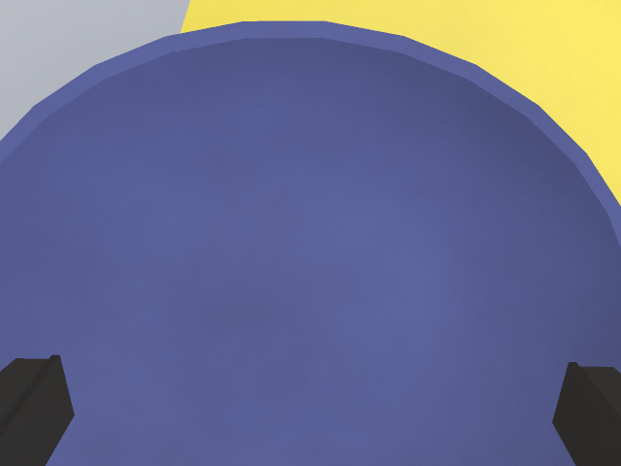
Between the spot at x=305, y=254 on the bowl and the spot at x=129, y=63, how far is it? Roughly 7 centimetres.
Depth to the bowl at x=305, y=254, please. Roughly 14.6 centimetres.
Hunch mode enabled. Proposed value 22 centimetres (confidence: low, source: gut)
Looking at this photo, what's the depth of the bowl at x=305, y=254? Roughly 14.6 centimetres.
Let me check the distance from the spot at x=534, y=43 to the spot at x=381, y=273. Roughly 7.2 centimetres.
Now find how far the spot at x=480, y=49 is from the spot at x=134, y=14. Roughly 8.6 centimetres.
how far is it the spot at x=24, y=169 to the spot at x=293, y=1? Roughly 7.3 centimetres.
